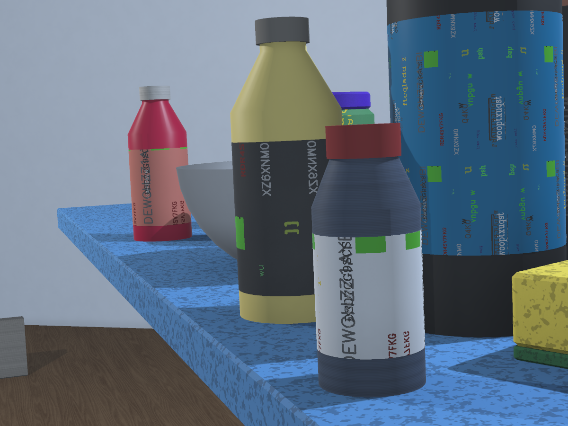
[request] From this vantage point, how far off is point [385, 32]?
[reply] approx. 140.7 inches
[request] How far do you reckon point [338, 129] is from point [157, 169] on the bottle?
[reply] approx. 21.8 inches
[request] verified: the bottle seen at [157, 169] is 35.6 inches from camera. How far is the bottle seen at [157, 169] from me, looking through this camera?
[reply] 35.6 inches
